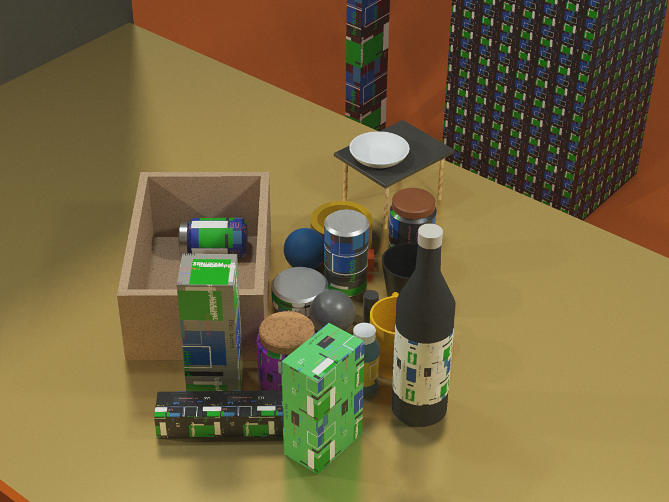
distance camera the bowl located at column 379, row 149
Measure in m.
about 2.1 m
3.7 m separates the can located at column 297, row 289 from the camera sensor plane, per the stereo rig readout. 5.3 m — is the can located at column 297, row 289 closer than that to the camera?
yes
